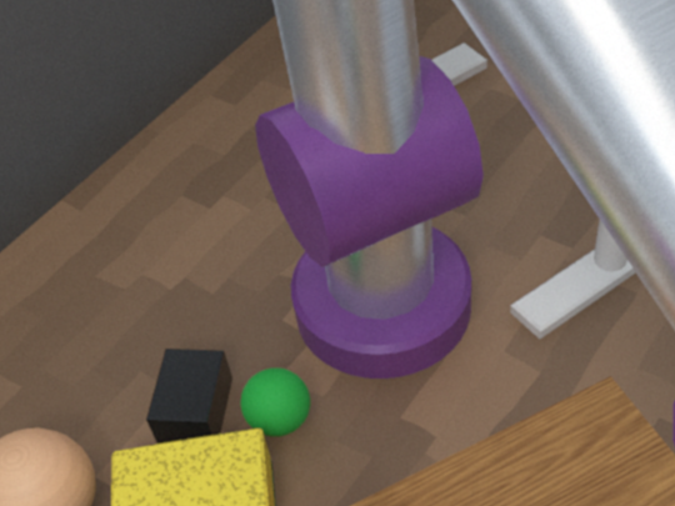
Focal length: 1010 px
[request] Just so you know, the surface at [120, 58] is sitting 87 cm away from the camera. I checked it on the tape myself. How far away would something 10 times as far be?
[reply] It works out to 870 cm.
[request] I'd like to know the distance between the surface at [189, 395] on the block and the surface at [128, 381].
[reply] 7 cm
